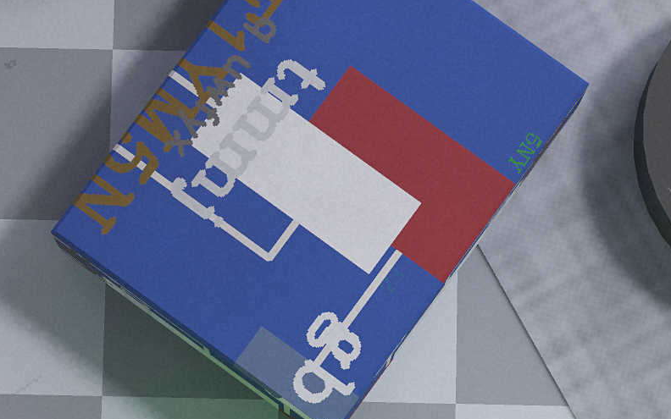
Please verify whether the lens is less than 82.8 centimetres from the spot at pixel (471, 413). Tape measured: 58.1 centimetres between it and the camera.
yes
